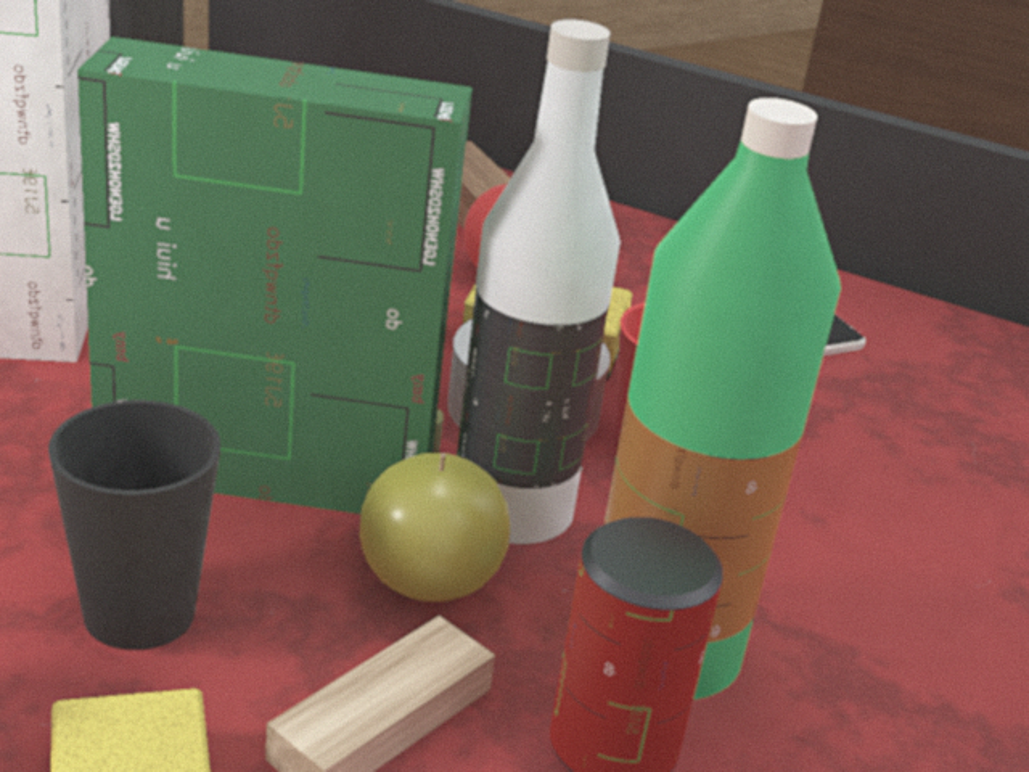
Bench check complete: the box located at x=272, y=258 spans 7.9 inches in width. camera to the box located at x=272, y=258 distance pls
The range from the camera to the box located at x=272, y=258 is 30.7 inches.
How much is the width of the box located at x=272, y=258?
Measured across, the box located at x=272, y=258 comes to 7.9 inches.
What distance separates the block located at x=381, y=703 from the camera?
Relative to the camera, the block located at x=381, y=703 sits at a depth of 27.5 inches.
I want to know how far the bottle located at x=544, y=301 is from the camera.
The bottle located at x=544, y=301 sits 30.5 inches from the camera.
